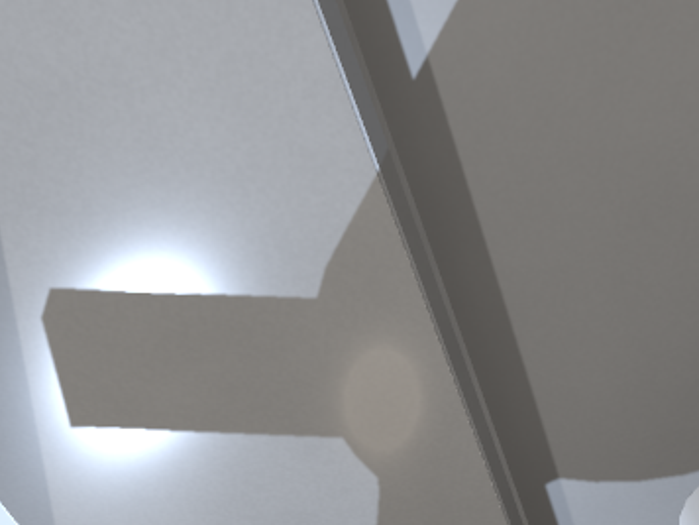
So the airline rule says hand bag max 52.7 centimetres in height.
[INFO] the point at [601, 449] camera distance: 12.6 centimetres
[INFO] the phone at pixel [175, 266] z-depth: 10.2 centimetres
